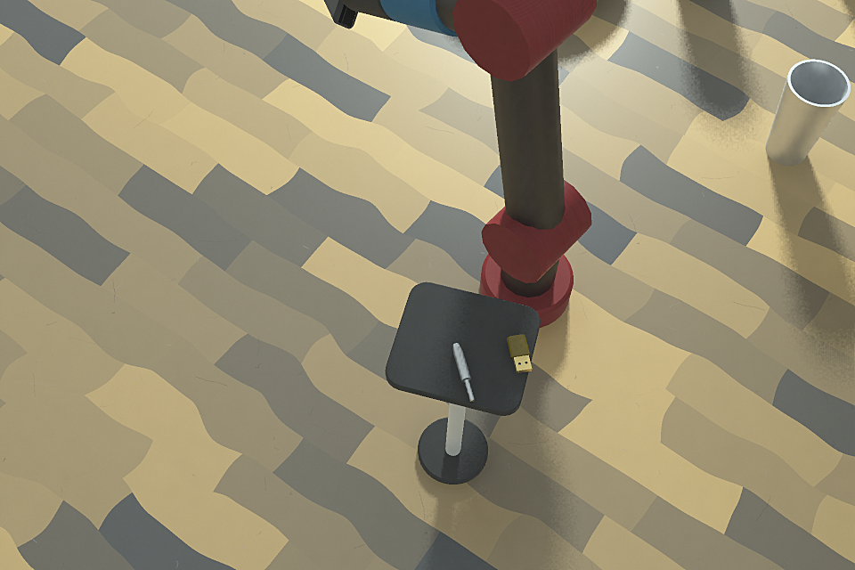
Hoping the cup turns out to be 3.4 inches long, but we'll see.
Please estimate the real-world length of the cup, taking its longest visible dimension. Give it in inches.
4.7 inches
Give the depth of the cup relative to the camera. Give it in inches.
44.4 inches
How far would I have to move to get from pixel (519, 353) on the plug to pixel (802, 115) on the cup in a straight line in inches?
19.8 inches
